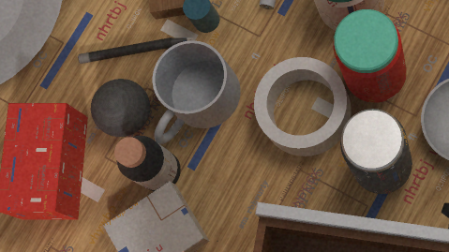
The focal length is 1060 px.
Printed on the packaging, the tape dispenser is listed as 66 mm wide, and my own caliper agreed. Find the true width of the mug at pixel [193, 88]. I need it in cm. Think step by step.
Distance ≈ 118.6 cm
Endpoints: (157, 97), (234, 72)
Span in pixels = sqrt((234 - 157)^2 + (97 - 72)^2) = 81 px
Real span = distance * span in pixels / focal length = 118.6 * 81 / 1060 = 9.1 cm
